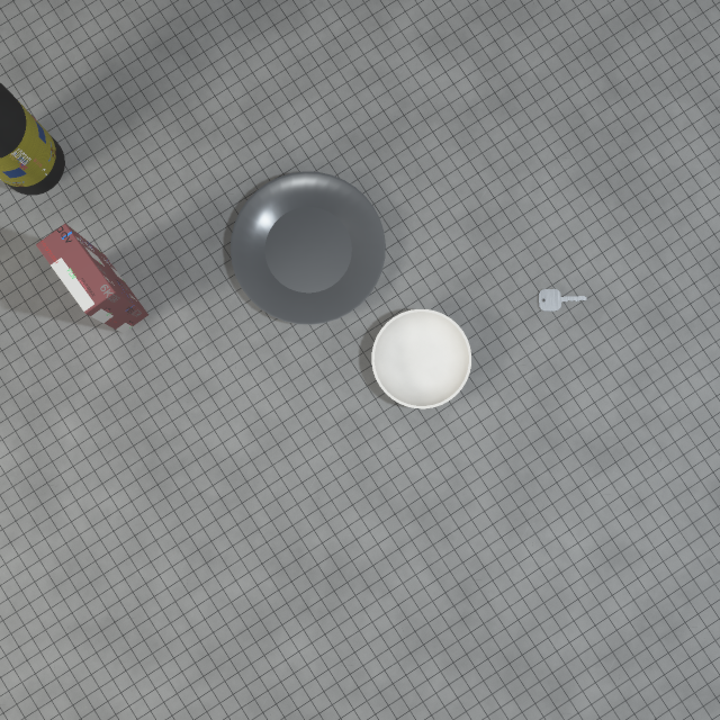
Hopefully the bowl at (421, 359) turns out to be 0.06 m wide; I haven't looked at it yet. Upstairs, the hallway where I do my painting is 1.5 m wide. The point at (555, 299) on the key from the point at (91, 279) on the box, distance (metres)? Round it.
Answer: 0.52 m.
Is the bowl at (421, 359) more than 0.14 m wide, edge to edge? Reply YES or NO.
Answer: NO.
